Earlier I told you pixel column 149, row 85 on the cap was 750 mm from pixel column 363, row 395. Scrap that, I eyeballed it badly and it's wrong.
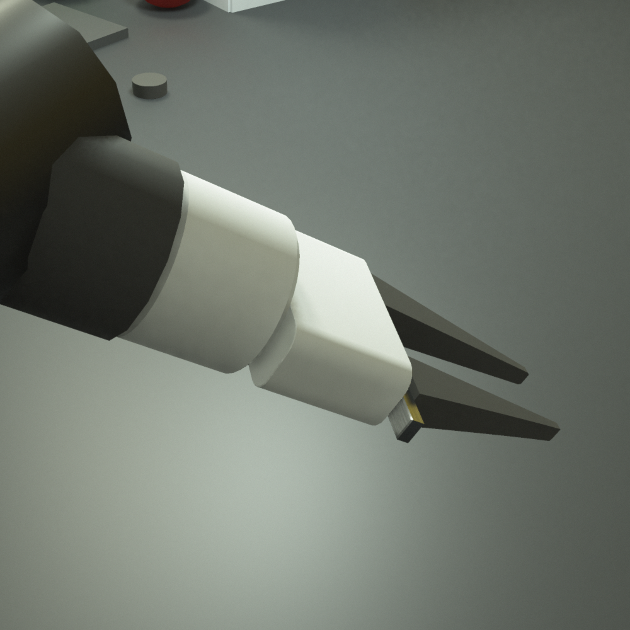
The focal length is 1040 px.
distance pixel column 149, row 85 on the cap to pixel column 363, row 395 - 610 mm
